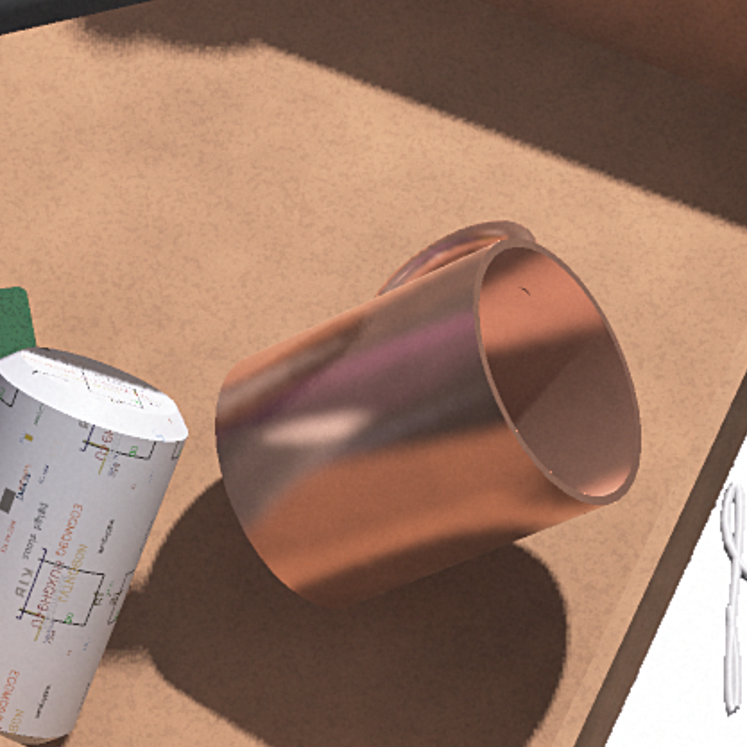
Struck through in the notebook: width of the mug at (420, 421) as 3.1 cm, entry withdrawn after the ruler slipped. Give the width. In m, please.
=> 0.087 m
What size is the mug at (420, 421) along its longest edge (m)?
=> 0.134 m
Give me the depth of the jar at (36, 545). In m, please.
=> 1.05 m
